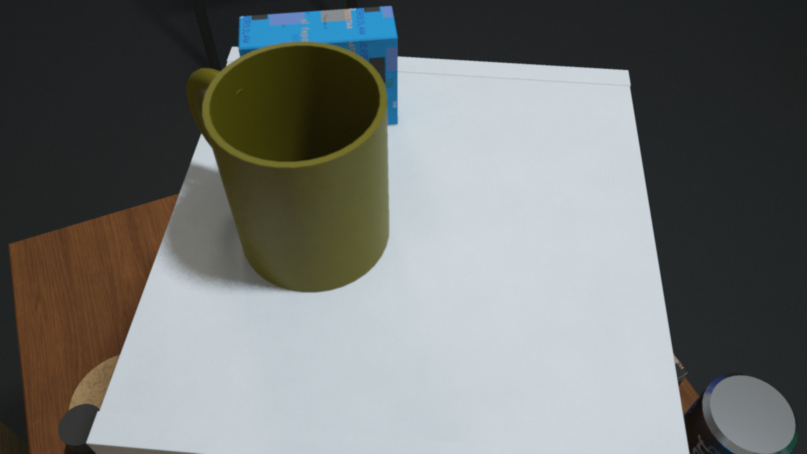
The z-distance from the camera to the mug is 35.9 centimeters.
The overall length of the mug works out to 12 centimeters.
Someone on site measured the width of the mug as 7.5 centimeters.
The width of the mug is 7.5 centimeters.
